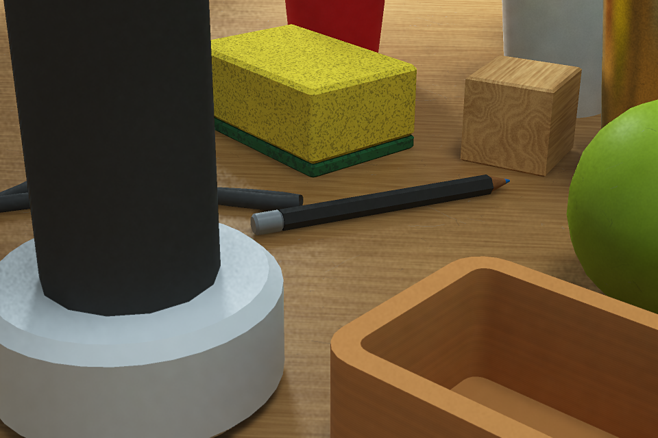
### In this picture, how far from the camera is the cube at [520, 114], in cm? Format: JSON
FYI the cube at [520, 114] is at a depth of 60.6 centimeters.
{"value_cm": 60.6}

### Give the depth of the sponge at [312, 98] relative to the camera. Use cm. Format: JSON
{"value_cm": 59.1}

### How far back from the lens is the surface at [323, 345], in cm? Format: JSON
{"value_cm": 44.5}

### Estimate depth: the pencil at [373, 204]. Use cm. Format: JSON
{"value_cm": 55.9}

